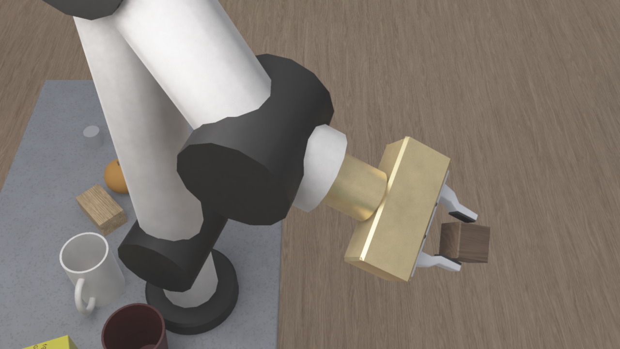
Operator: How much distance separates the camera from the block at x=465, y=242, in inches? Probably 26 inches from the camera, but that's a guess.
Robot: ~23.9 inches.
